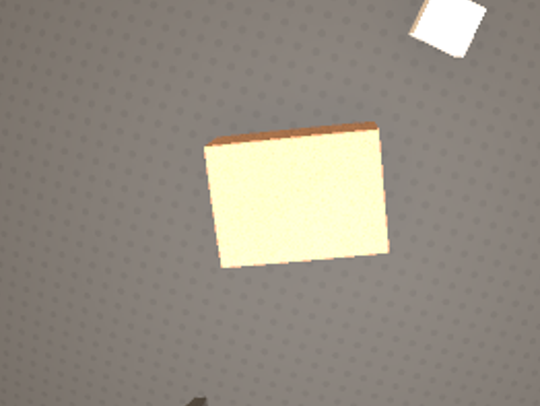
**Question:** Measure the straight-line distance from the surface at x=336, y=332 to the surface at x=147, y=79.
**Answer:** around 0.258 metres

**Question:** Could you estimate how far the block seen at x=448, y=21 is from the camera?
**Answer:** around 0.416 metres

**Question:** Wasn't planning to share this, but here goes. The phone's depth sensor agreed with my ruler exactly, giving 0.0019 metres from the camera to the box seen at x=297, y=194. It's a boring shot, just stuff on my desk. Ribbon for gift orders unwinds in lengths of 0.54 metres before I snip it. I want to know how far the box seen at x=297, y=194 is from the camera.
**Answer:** About 0.443 metres, going by the photo. Is 0.0019 metres a typo?

